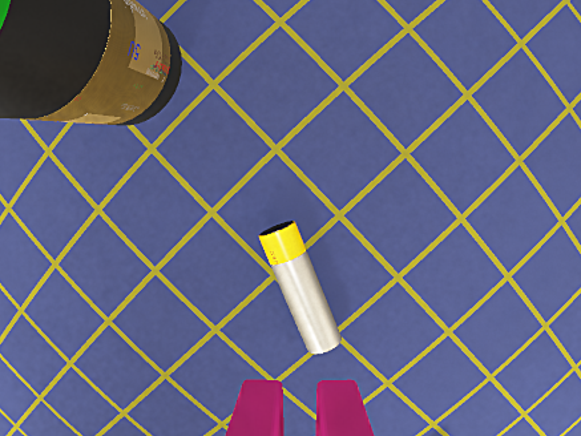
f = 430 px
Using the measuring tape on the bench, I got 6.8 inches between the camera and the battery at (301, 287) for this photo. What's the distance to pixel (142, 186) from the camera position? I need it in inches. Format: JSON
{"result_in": 7.3}
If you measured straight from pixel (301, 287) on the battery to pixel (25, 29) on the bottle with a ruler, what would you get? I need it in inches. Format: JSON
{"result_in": 5.3}
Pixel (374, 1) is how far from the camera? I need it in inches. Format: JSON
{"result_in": 6.6}
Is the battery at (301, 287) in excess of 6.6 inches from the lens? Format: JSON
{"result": true}
